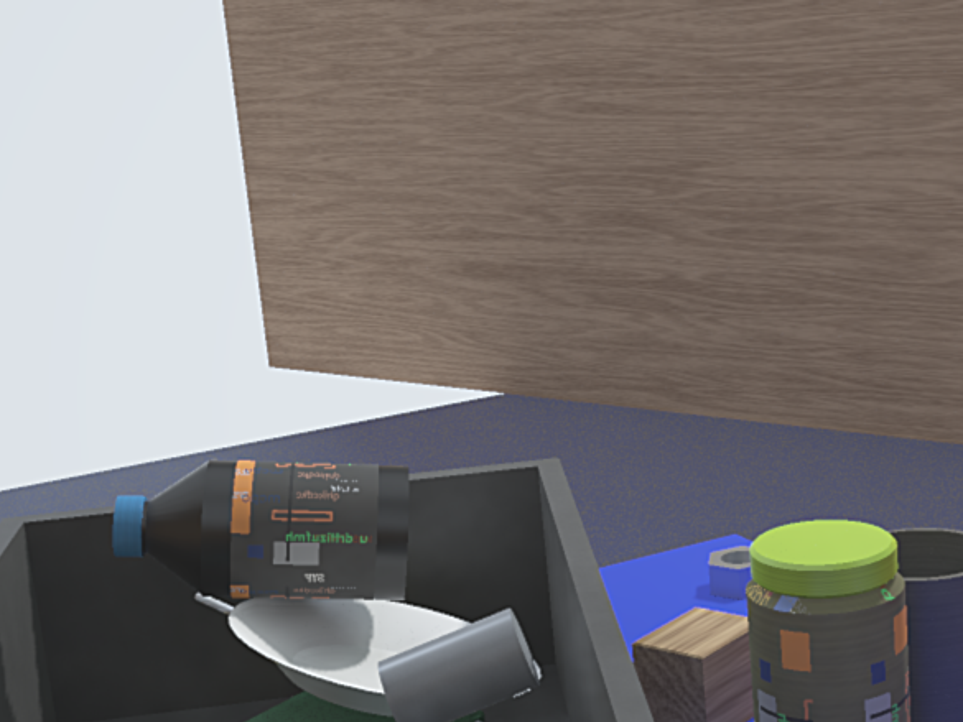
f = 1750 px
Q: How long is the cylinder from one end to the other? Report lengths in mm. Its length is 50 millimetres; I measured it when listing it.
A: 50 millimetres
